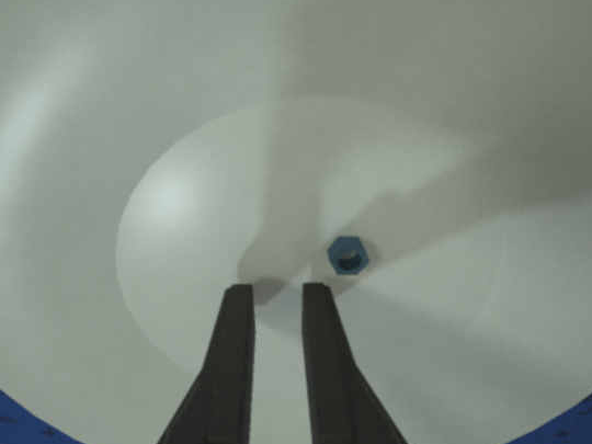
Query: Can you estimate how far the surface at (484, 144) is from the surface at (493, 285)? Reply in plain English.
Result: The straight-line distance between the surface at (493, 285) and the surface at (484, 144) is 4.8 centimetres.
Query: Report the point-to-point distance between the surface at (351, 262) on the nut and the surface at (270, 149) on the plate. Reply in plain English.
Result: Measured point to point, the surface at (351, 262) on the nut and the surface at (270, 149) on the plate are 3.9 centimetres apart.
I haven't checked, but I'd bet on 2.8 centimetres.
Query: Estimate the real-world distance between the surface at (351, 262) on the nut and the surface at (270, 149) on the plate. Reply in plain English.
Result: The straight-line distance between the surface at (351, 262) on the nut and the surface at (270, 149) on the plate is 3.9 centimetres.
